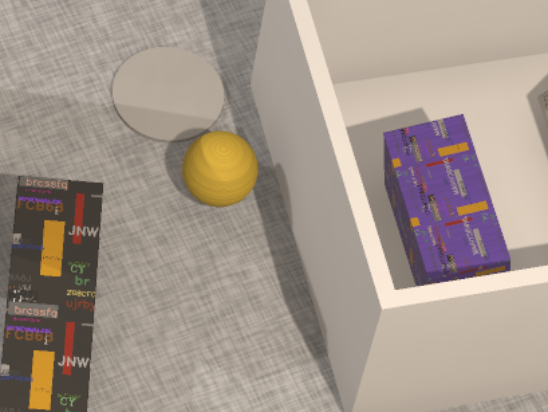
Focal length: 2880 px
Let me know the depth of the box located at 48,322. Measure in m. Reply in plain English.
It's about 2.02 m away.
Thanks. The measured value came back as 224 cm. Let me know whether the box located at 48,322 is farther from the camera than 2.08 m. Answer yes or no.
yes
